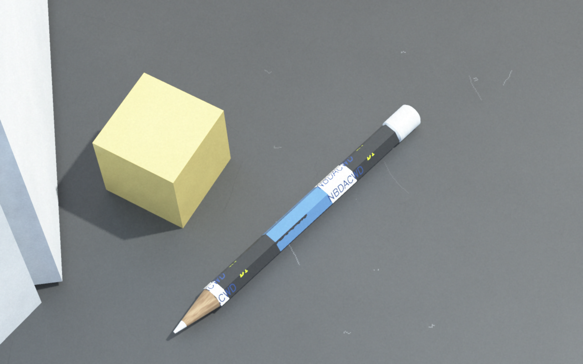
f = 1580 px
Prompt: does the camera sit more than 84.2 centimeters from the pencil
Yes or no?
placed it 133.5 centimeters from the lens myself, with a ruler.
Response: yes

